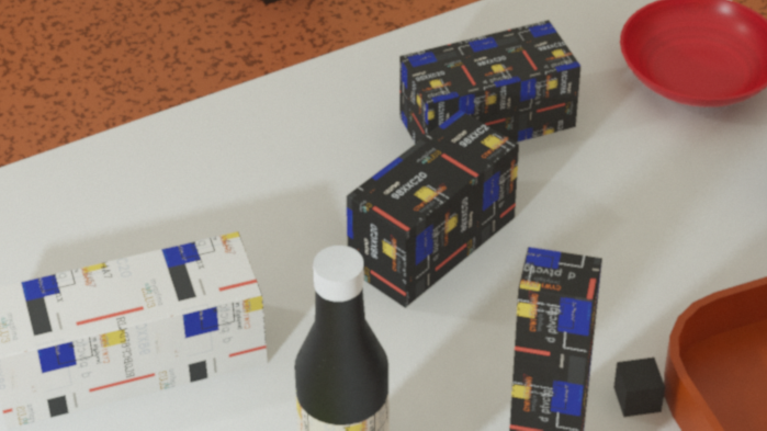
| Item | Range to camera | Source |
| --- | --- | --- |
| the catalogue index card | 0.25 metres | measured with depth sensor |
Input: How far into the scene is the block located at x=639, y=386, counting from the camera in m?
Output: 1.28 metres
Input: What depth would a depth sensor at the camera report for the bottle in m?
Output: 1.12 metres
